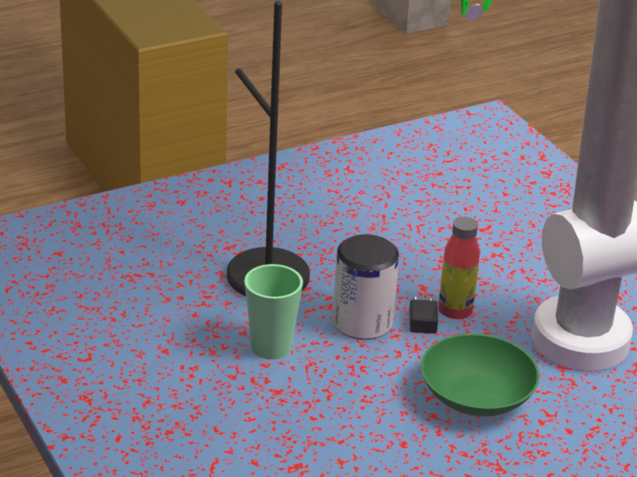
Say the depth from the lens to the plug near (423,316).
About 6.4 ft.

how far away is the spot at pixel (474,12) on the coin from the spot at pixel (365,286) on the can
About 1.3 ft.

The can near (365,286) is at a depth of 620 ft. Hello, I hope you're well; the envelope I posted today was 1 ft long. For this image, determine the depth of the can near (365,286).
It looks closer to 6.2 ft, so I'd double-check that 620 ft.

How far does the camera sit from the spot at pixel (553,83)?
About 12.9 ft.

